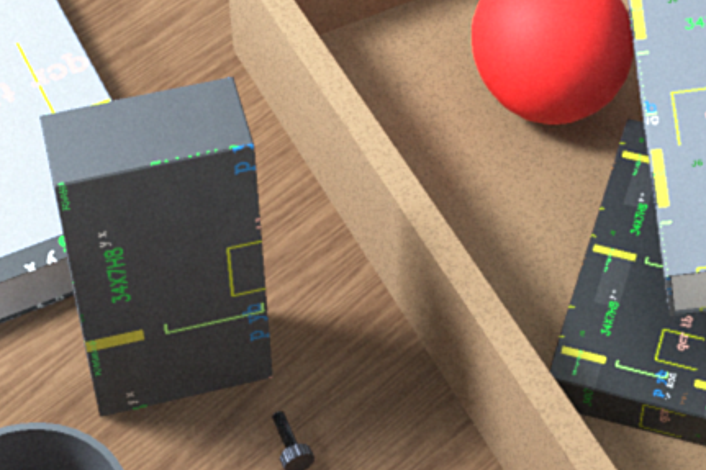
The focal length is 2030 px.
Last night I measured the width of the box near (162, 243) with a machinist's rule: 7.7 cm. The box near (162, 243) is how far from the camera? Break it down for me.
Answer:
True span = 7.7 cm (as stated)
Edge pixels: (70, 265), (259, 228)
Span in the image = √((259 - 70)² + (265 - 228)²) = 193 px
Distance = focal length · true span / span in the image = 2030 · 7.7 / 193 = 81.0 cm
